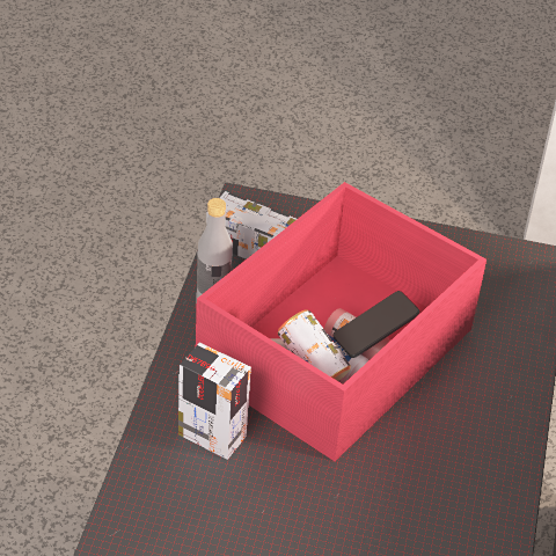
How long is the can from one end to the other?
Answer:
Roughly 0.4 feet
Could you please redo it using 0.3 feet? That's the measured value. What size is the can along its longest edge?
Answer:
0.3 feet
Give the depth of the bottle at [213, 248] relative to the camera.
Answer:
Roughly 6 feet
